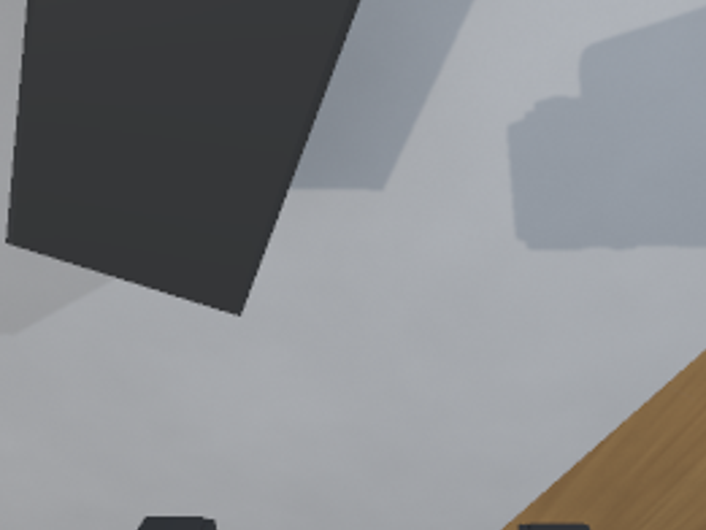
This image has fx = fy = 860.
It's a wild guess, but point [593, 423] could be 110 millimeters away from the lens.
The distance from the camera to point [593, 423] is 231 millimeters.
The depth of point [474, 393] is 228 millimeters.
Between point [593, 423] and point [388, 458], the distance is 61 millimeters.
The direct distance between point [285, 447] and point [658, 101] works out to 147 millimeters.
